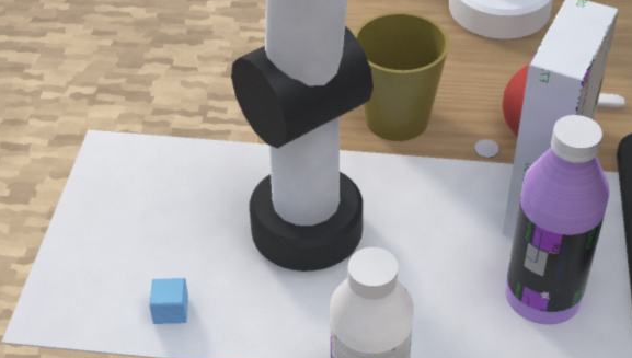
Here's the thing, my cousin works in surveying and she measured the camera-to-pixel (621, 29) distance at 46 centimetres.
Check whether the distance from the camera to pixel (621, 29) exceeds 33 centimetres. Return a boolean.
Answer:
true
